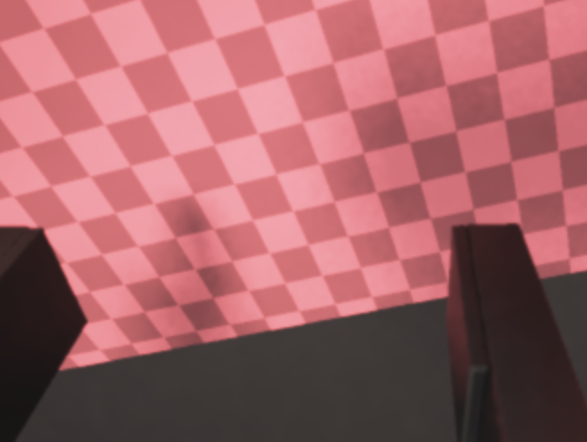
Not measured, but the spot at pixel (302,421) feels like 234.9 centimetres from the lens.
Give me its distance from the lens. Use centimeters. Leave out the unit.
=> 176.6
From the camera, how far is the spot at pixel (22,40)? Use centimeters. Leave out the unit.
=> 15.9
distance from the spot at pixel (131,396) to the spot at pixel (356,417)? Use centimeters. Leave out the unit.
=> 68.2
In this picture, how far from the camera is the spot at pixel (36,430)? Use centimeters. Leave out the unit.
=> 196.3
